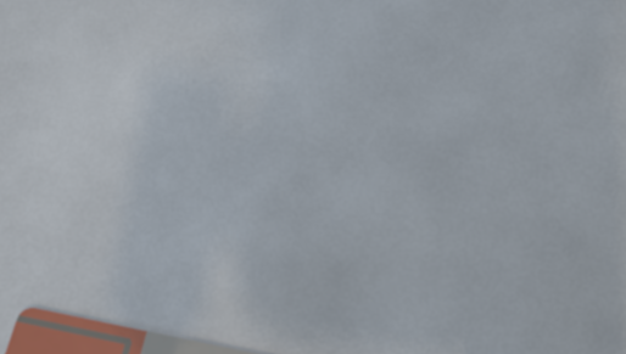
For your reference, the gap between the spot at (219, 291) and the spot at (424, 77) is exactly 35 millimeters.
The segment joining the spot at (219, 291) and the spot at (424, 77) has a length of 35 millimeters.
